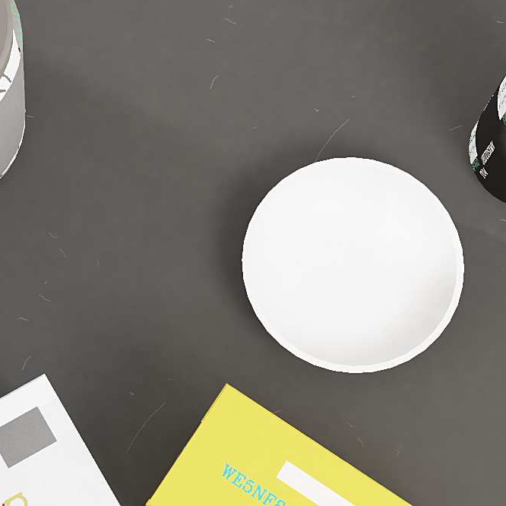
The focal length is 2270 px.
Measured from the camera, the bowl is 101.4 cm away.
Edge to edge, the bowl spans 9.7 cm.
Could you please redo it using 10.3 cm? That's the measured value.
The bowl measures 10.3 cm across.
